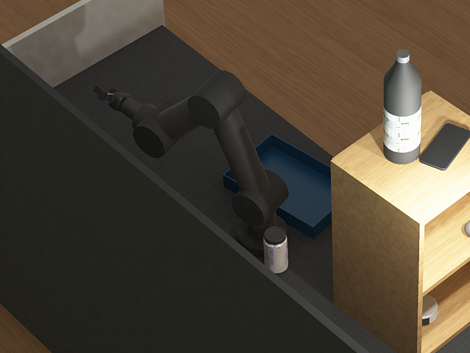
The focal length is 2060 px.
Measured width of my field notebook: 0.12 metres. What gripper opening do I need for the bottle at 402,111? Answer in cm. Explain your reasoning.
Distance from the camera ~ 477.5 cm
Opposite edges: (383, 106), (420, 106)
Apparent size = 420 - 383 = 37 px
True size = distance from the camera * apparent size / focal length = 477.5 * 37 / 2060 = 8.6 cm
